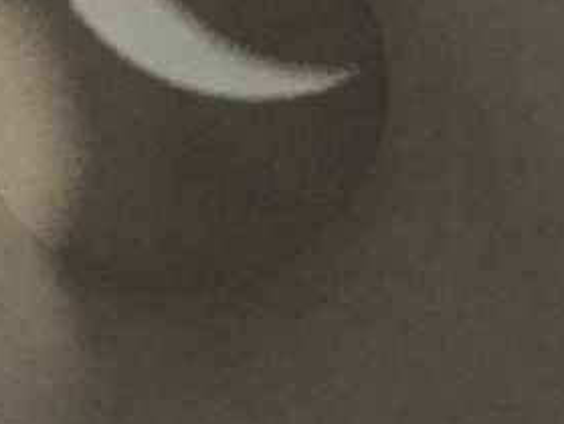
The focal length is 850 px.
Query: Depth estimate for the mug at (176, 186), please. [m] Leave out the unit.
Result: 0.17
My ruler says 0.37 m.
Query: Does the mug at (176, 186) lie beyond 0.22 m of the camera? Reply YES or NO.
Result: YES
